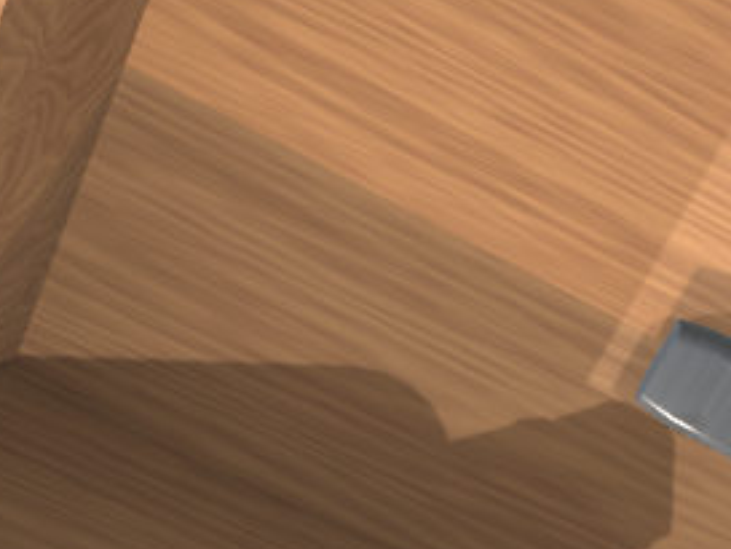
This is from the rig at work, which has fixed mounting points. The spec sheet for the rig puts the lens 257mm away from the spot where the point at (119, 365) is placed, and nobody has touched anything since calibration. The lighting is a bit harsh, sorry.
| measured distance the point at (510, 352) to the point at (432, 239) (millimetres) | 24 |
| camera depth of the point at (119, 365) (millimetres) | 257 |
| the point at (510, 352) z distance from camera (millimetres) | 238 |
